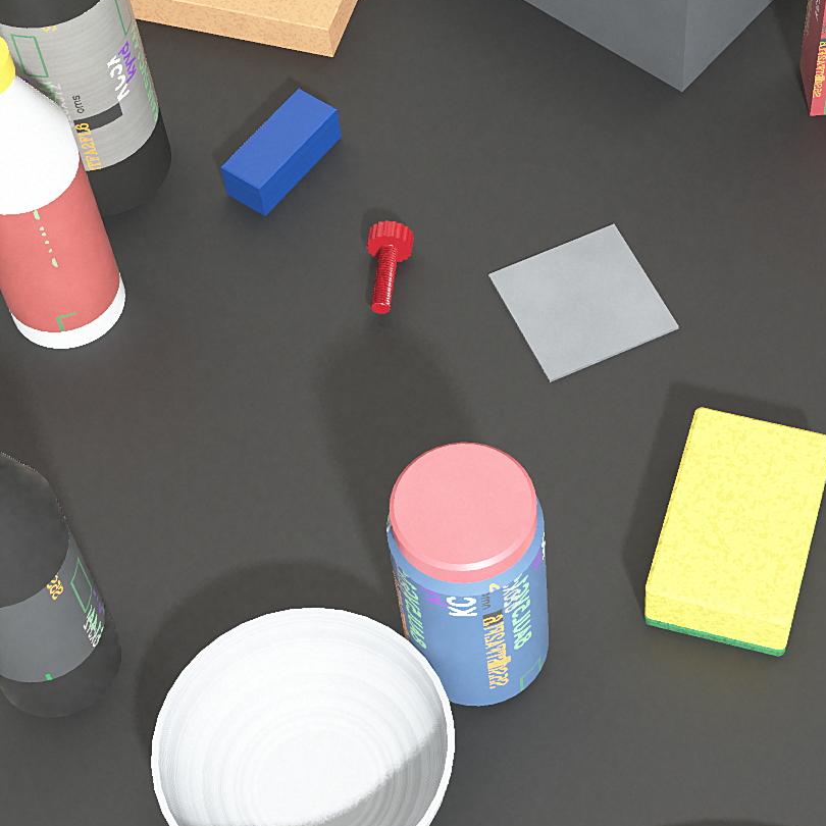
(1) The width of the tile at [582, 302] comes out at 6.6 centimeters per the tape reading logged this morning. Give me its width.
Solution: 6.6 centimeters
